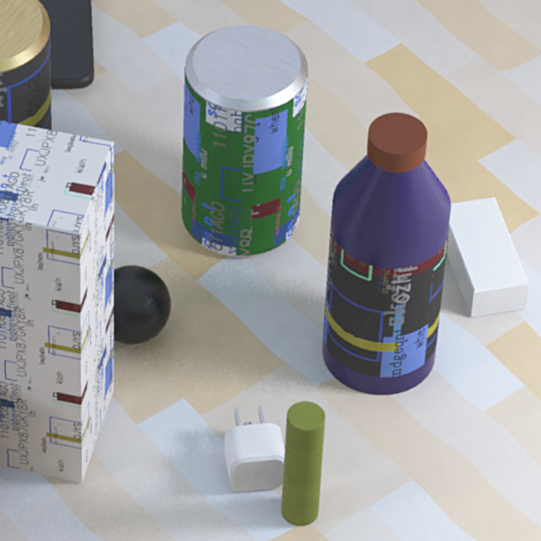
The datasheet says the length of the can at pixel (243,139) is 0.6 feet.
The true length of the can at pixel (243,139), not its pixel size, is 0.6 feet.
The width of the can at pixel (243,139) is 0.3 feet.
